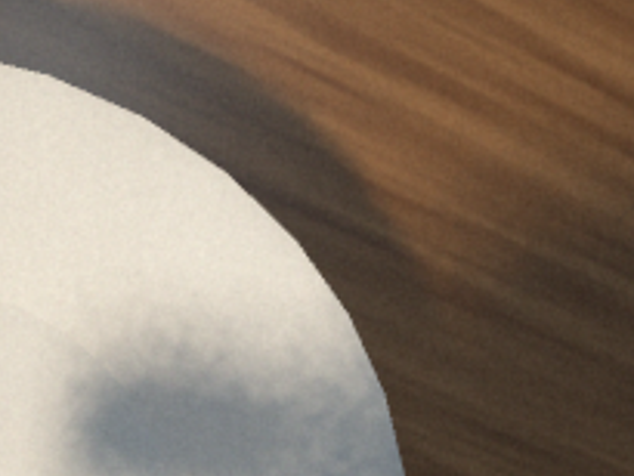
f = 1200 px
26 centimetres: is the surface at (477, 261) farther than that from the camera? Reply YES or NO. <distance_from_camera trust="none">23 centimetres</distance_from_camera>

NO

